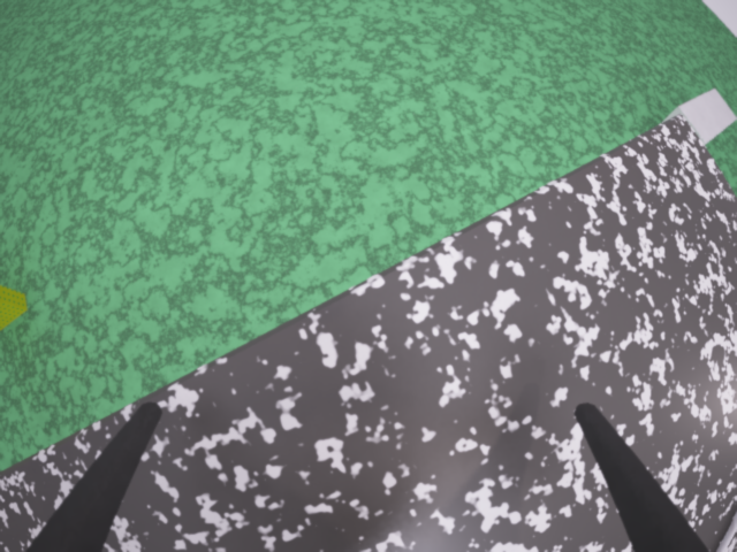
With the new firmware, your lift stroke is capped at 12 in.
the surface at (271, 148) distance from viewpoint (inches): 47
